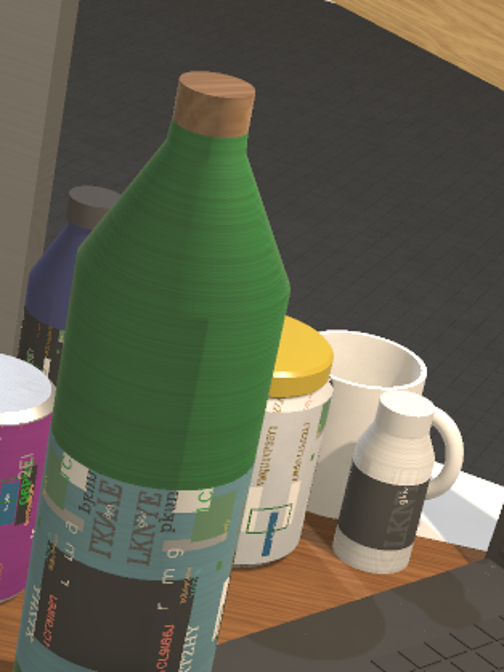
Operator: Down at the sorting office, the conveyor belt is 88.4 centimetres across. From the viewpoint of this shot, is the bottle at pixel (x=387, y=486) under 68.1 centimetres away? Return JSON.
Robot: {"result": false}
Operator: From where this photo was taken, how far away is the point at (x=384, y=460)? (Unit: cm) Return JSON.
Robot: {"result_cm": 105.5}
